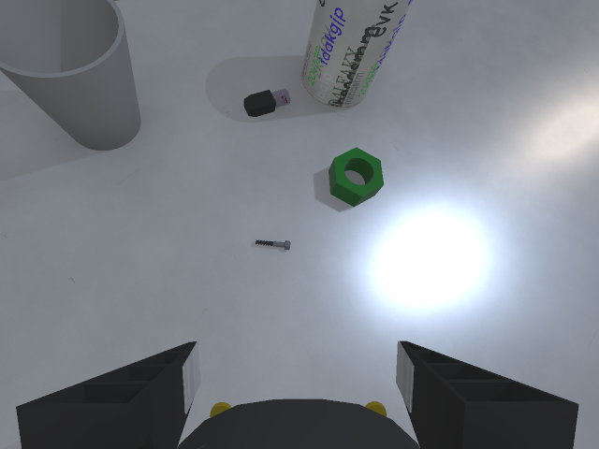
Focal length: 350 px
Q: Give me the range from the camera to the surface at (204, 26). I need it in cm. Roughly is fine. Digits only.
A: 33
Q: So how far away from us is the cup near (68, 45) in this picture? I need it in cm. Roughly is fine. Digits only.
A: 24
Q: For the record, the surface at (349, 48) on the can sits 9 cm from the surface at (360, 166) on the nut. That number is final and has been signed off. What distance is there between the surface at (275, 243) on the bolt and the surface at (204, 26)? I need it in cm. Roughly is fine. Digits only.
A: 22
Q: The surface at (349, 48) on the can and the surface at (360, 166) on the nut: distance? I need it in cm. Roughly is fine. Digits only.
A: 9
